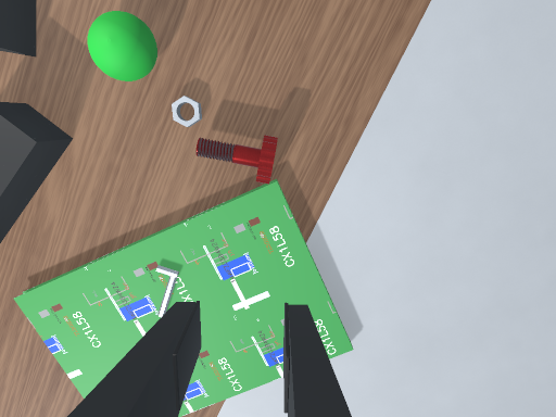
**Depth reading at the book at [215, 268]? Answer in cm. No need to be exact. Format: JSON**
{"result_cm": 24}

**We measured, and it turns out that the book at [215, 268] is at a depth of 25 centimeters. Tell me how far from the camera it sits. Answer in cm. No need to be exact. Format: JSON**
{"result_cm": 25}

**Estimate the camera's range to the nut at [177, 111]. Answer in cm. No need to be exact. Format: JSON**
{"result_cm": 23}

